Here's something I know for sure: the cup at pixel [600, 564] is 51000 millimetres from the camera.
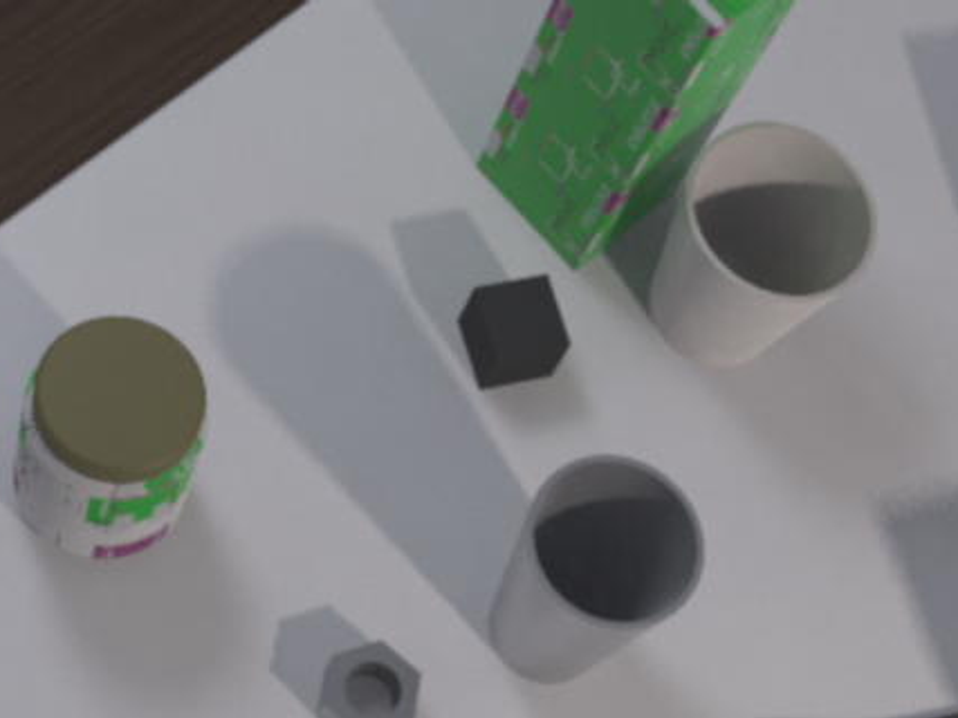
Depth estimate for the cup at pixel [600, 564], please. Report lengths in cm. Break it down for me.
51000 millimetres can't be right, so I'll go by the picture.
Physical size ≈ 7.0 cm
Opposite edges: (537, 491), (632, 638)
Size in pixels = √((632 - 537)² + (638 - 491)²) = 175 px
Focal length ≈ 2440 px
Depth = focal length · physical size / size in pixels = 2440 · 7.0 / 175 = 97.6 cm
